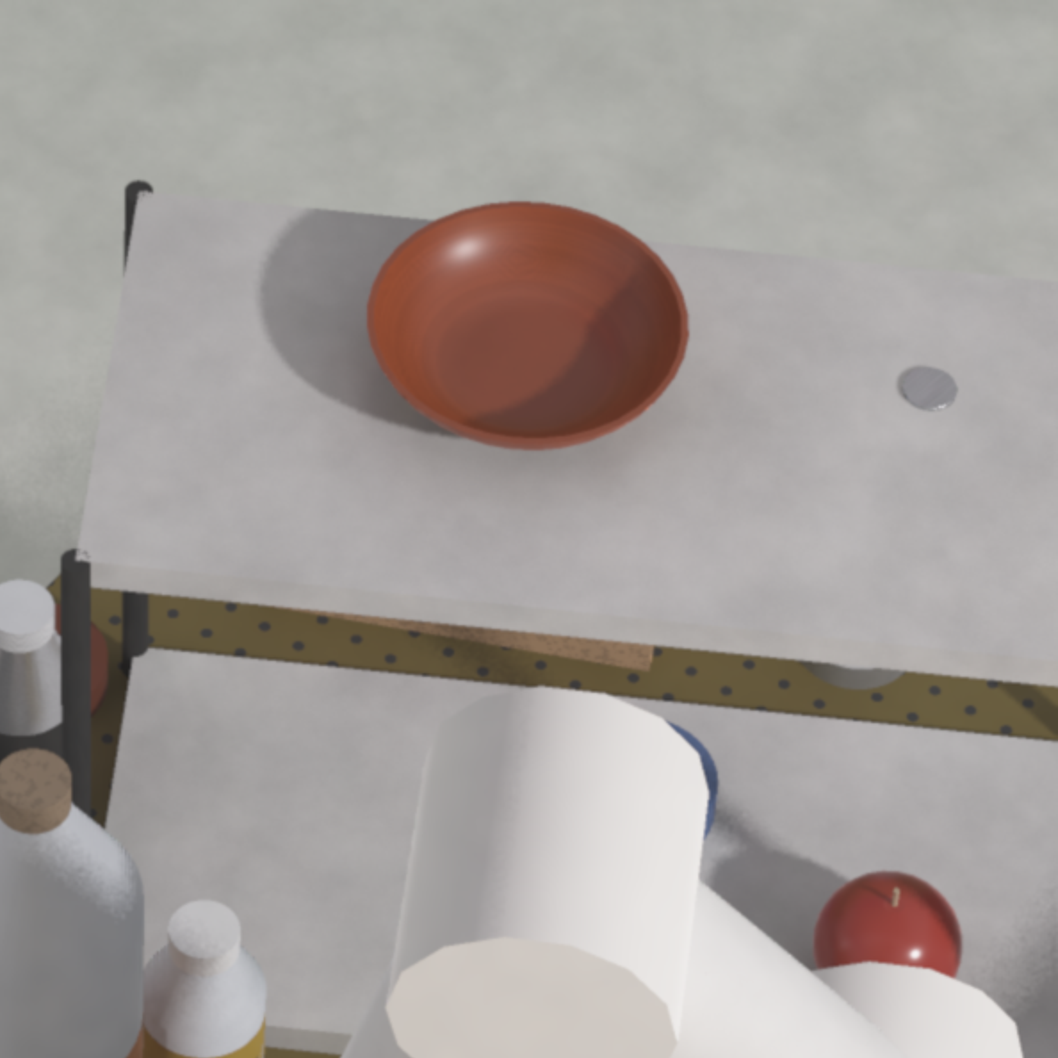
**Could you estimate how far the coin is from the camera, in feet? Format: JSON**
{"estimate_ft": 8.7}

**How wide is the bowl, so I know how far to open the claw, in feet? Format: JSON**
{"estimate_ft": 0.4}

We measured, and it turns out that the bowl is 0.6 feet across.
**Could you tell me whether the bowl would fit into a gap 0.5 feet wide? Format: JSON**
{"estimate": false}

